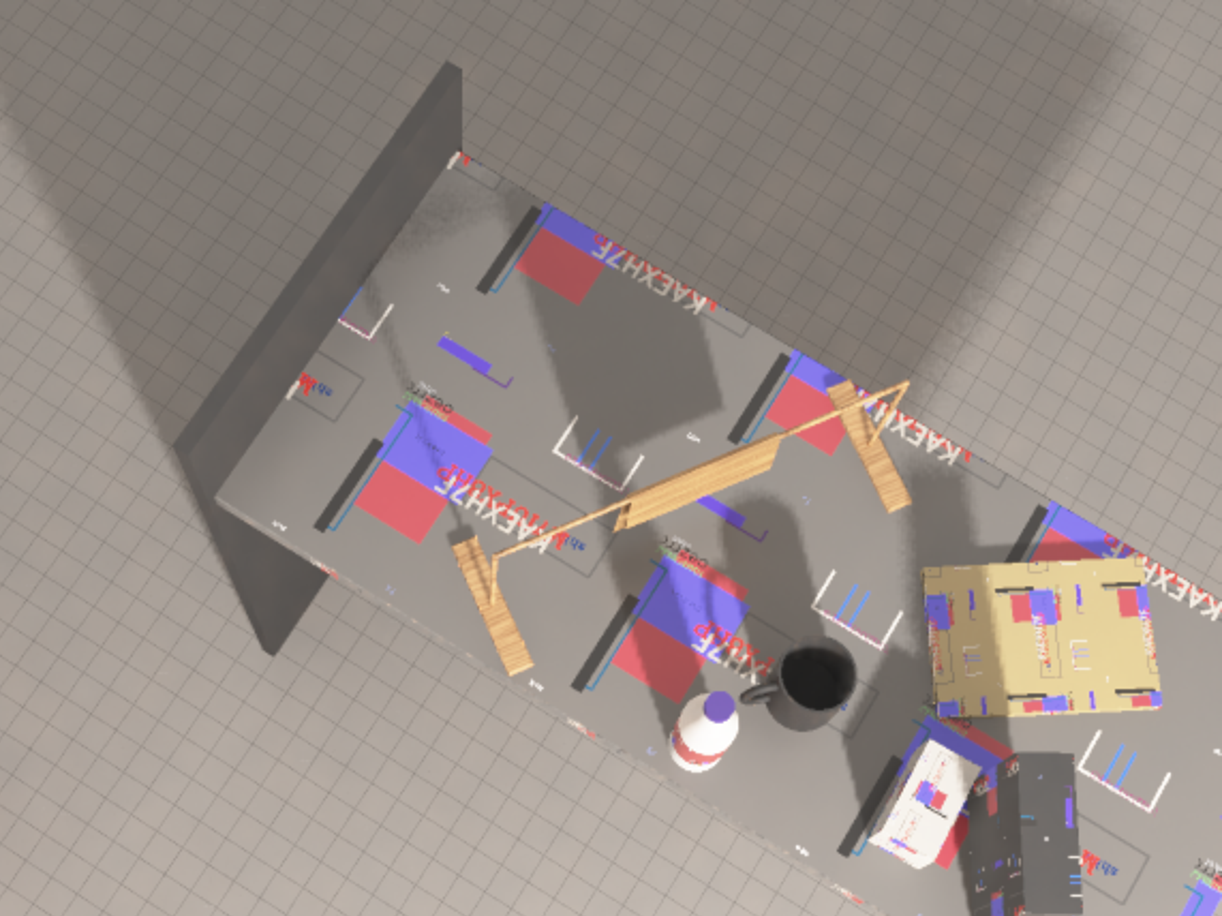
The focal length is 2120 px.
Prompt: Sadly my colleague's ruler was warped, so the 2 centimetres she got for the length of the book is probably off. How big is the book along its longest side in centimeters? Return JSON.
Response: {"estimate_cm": 25}

